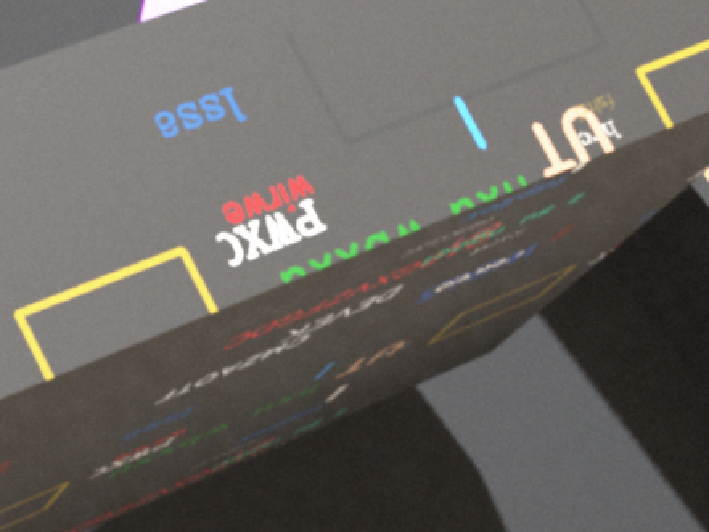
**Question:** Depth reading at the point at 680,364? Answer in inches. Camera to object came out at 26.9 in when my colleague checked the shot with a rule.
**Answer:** 26.9 in from the camera.

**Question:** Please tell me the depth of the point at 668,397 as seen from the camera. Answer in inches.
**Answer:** It's 26.7 in away.

